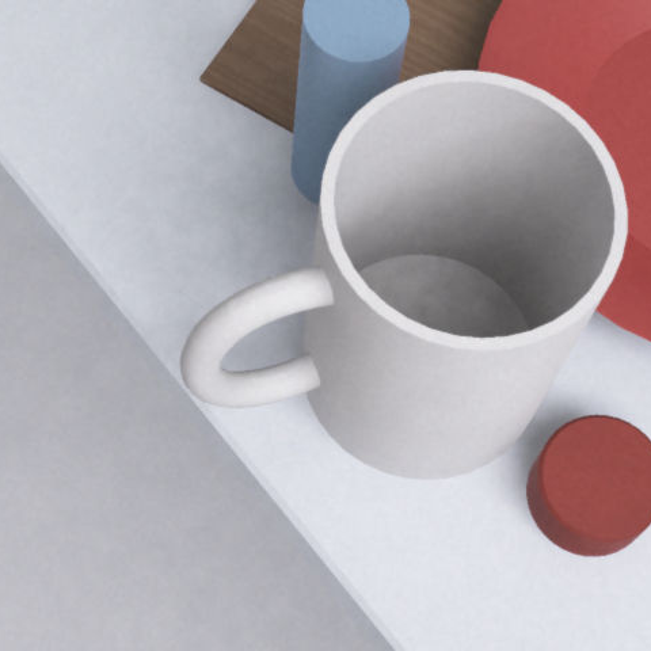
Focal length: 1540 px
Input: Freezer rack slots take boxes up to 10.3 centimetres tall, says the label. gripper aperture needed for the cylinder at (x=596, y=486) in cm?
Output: Roughly 4 cm.
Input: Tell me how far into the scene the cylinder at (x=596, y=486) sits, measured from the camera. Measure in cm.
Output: I'd say 43 cm.
